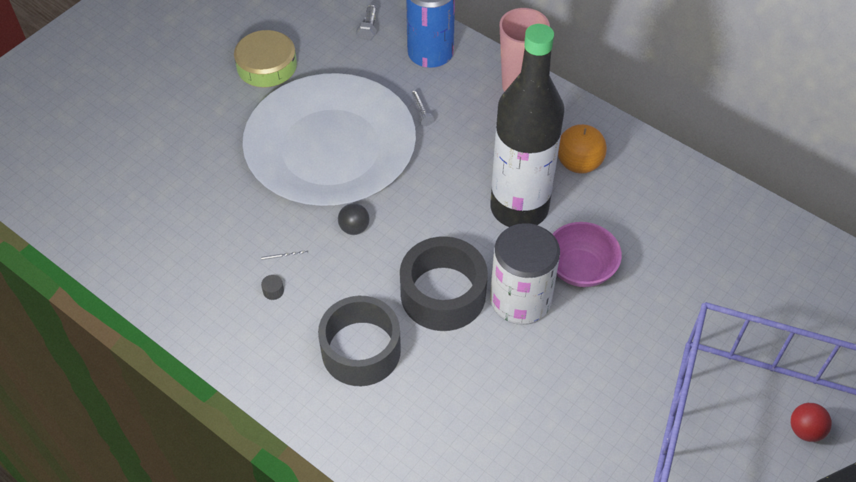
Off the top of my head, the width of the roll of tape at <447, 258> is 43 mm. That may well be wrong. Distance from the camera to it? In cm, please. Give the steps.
Real size ≈ 10.1 cm
Edge pixels: (400, 283), (487, 283)
Size in pixels = 487 - 400 = 87 px
Focal length ≈ 1050 px
Distance from the camera = focal length × real size / size in pixels = 1050 × 10.1 / 87 = 121.9 cm
